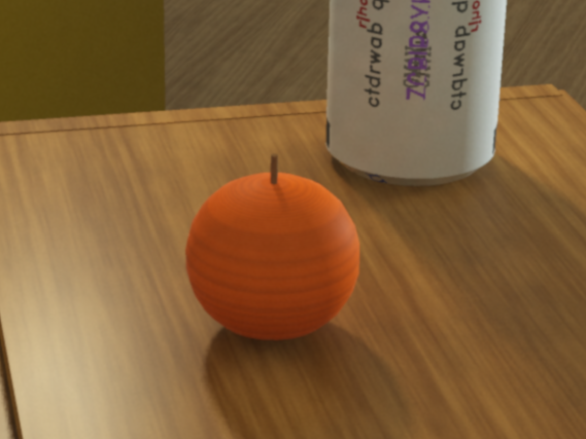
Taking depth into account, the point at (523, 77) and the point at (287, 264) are 130.2 in apart.
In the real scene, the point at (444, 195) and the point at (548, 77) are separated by 124.6 in, point to point.
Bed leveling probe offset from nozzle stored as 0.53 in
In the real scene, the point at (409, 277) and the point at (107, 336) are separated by 4.6 in, point to point.
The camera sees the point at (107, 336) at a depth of 23.8 in.
